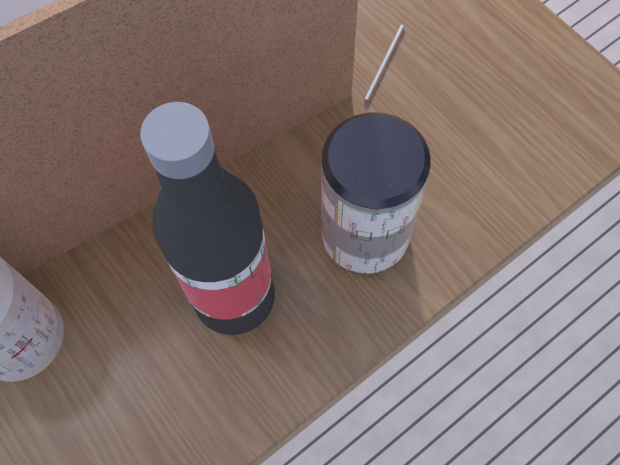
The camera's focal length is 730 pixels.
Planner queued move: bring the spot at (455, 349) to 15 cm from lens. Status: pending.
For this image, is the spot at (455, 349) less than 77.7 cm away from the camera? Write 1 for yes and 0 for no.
0

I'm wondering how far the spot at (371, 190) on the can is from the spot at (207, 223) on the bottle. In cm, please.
10.8

